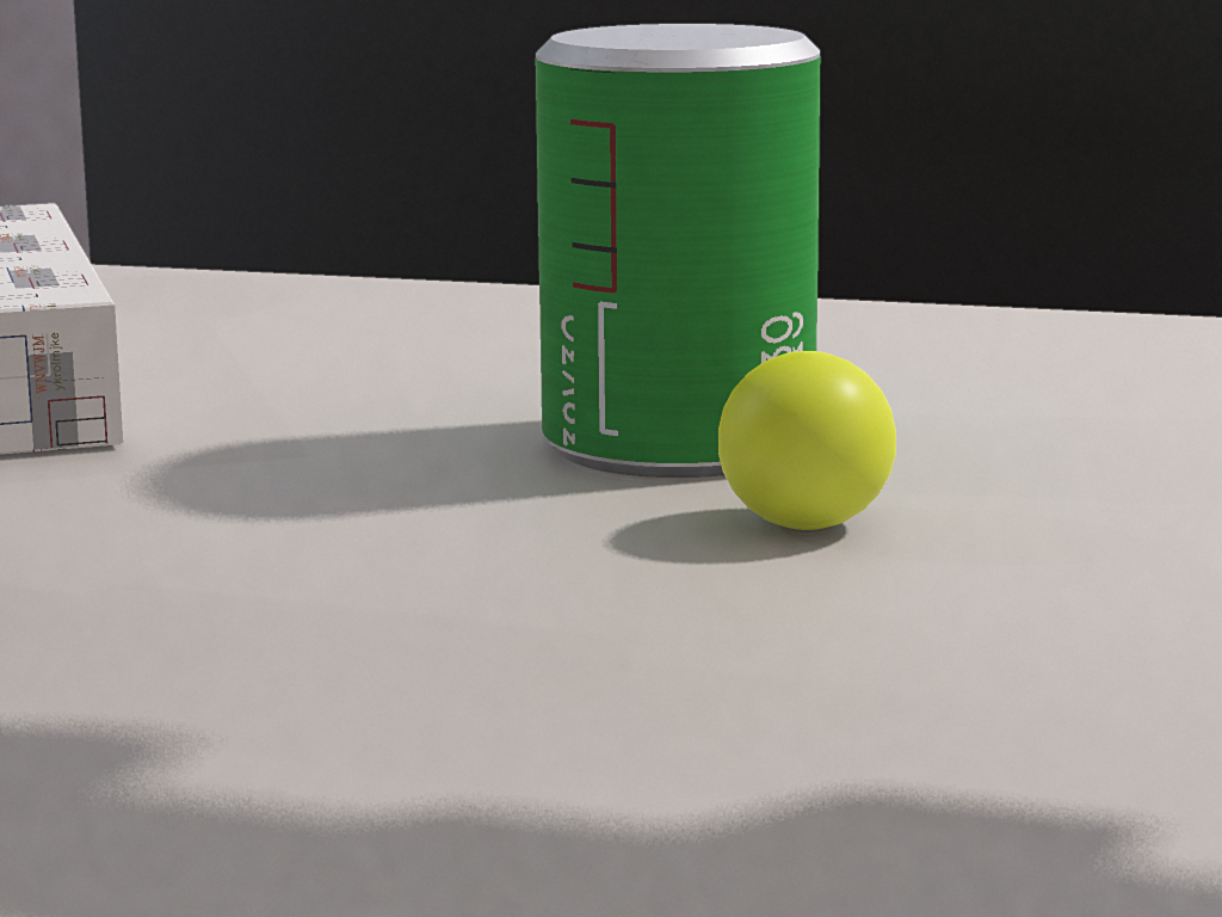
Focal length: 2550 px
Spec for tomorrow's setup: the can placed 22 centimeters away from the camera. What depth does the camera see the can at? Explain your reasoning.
Actual span ≈ 7.2 cm
Edge pixels: (538, 250), (816, 250)
Apparent span = 816 − 538 = 278 px
Depth = focal length × actual span / apparent span = 2550 × 7.2 / 278 = 66.0 cm
